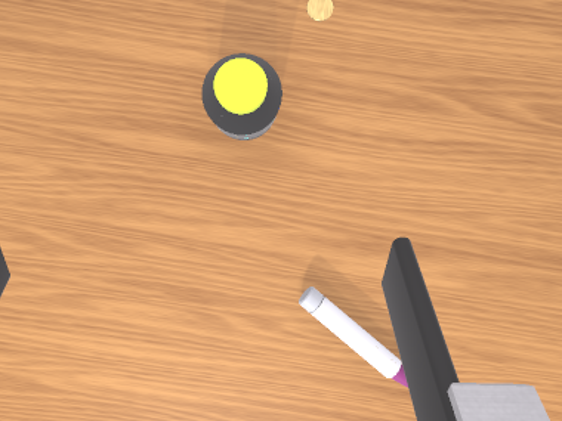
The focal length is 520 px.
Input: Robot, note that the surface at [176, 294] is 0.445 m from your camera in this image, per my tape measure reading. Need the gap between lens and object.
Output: 0.445 m
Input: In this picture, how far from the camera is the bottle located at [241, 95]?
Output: 0.316 m
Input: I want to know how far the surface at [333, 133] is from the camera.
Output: 0.441 m
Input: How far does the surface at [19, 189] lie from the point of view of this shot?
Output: 0.431 m
